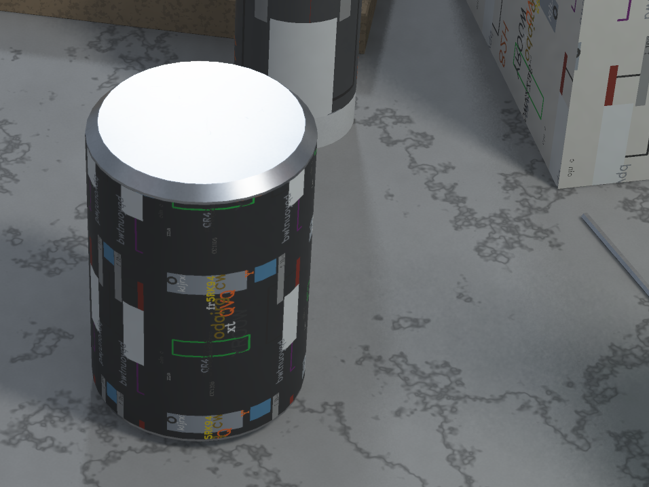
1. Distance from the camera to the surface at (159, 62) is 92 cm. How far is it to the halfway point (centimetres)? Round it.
46 cm
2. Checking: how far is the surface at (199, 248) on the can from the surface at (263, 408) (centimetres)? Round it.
8 cm
